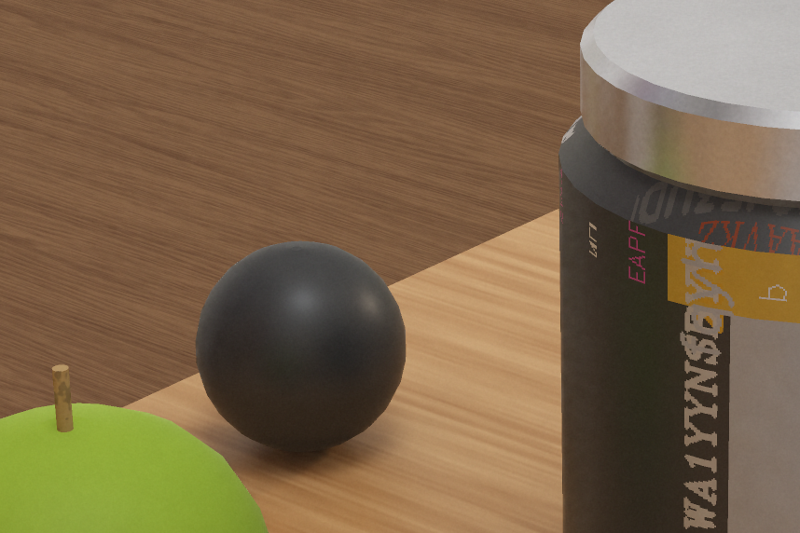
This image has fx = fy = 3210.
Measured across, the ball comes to 3.9 cm.
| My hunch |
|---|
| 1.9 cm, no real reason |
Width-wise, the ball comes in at 3.9 cm.
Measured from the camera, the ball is 58.7 cm away.
